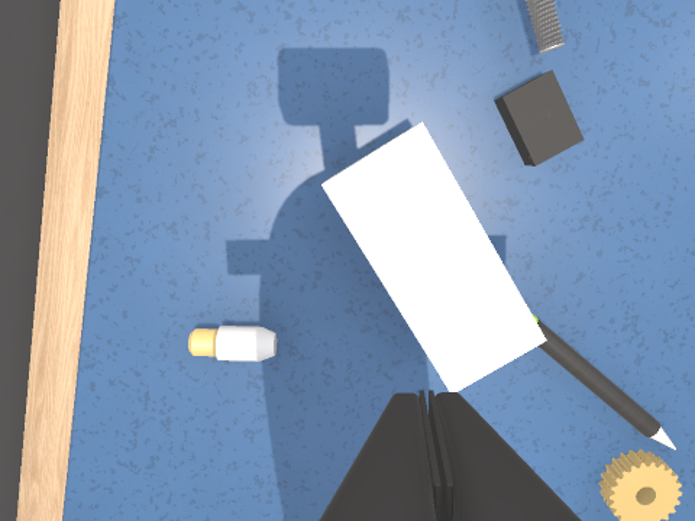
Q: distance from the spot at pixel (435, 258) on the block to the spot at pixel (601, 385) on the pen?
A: 12.5 centimetres
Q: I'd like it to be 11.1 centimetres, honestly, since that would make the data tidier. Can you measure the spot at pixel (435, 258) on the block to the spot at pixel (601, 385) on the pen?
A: 12.5 centimetres
